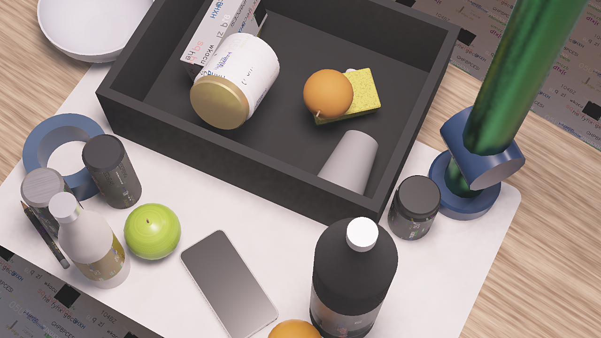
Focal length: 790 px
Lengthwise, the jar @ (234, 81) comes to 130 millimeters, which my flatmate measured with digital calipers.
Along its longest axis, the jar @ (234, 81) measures 130 millimeters.
